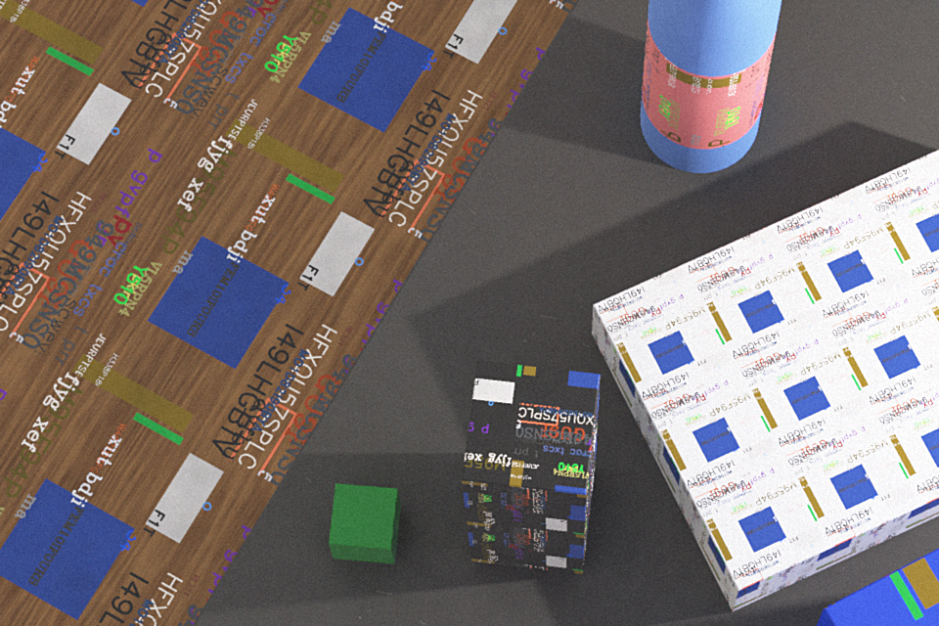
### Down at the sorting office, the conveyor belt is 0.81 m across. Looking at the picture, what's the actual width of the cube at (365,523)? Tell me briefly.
Around 0.04 m, I'd say.

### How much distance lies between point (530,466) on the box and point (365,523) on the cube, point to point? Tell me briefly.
Roughly 0.18 m in a straight line.

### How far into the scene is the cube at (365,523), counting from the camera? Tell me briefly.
Roughly 1.59 m.

